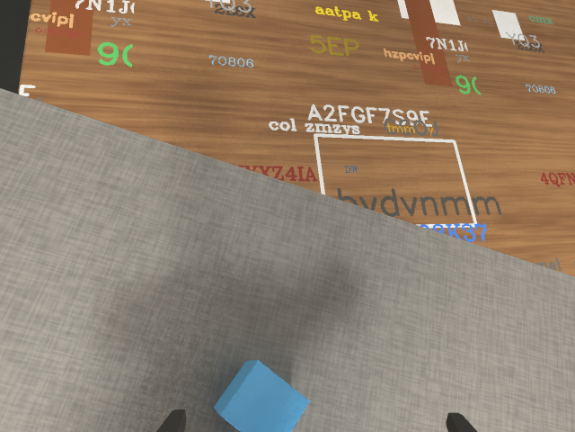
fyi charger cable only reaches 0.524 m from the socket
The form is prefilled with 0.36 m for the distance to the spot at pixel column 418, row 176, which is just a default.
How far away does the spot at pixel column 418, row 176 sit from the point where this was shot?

About 0.358 m.

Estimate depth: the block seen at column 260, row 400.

About 0.222 m.

